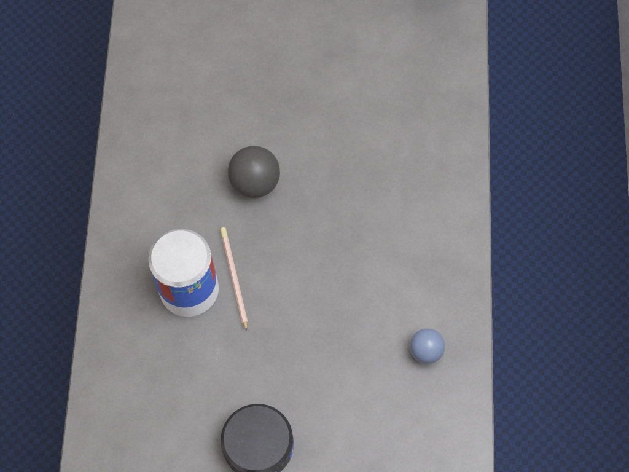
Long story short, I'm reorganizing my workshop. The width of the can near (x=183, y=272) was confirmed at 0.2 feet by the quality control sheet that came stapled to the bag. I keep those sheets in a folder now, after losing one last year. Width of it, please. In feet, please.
0.2
